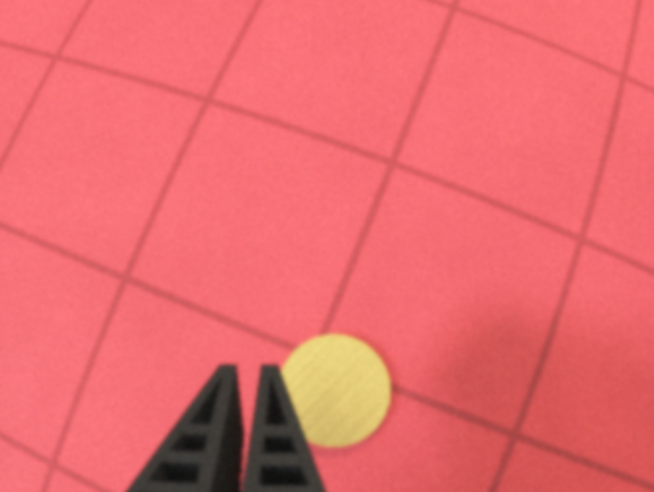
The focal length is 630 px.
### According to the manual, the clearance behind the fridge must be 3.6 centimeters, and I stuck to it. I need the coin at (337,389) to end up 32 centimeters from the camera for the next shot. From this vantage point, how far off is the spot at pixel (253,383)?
About 13.1 centimeters.

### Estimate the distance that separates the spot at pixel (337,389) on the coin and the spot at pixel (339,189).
About 4.4 centimeters.

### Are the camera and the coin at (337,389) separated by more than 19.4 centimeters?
No.

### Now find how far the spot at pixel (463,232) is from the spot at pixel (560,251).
About 2.3 centimeters.

